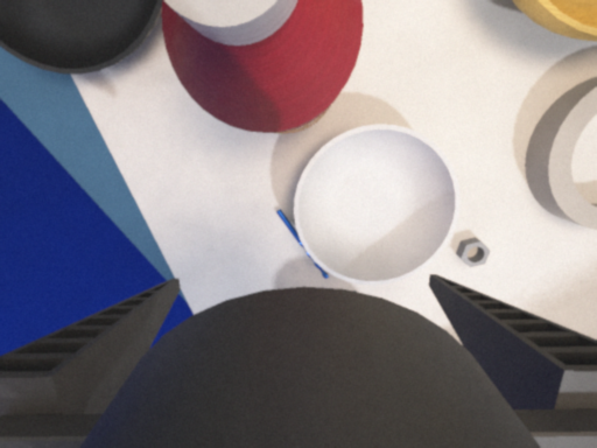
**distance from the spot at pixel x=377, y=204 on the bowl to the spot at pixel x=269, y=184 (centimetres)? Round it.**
8 centimeters.

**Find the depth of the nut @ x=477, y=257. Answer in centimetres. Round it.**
25 centimeters.

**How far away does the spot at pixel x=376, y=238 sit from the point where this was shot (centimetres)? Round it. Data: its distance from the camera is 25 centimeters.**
25 centimeters.

